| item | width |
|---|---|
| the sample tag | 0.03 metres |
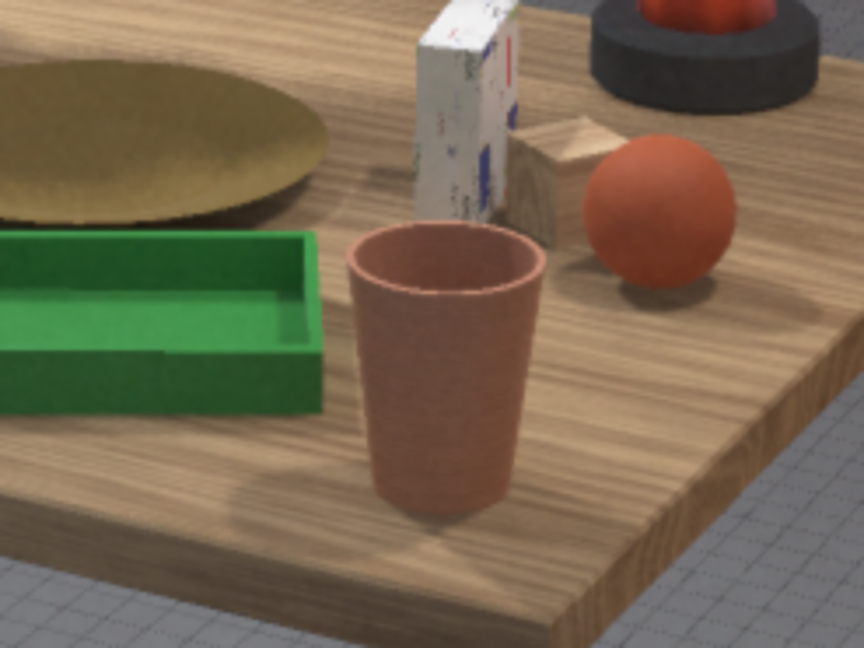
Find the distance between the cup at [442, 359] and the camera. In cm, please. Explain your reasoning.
Real size ≈ 6.2 cm
Edge pixels: (362, 367), (526, 367)
Size in pixels = 526 - 362 = 164 px
Focal length ≈ 4070 px
Distance = focal length × real size / size in pixels = 4070 × 6.2 / 164 = 153.9 cm
